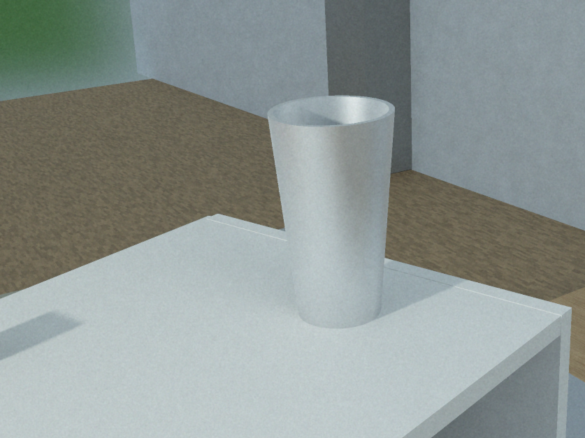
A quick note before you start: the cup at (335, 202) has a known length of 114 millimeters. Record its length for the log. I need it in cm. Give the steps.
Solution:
Actual size ≈ 11.4 cm (your figure)
So the length is 11.4 cm.
